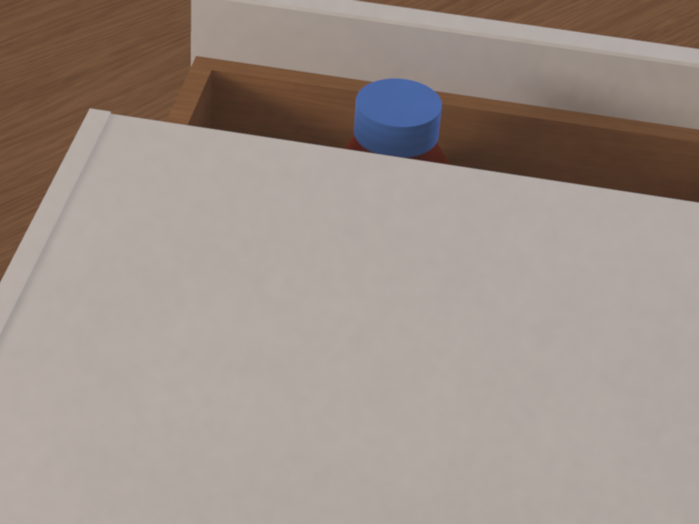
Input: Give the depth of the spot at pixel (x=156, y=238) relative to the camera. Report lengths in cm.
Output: 59.3 cm
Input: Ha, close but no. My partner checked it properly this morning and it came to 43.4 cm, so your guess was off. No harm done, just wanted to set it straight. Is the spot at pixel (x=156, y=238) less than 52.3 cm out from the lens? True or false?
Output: true
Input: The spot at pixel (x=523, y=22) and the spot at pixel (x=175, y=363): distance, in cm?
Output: 180.2 cm
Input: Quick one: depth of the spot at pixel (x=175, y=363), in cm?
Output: 40.2 cm
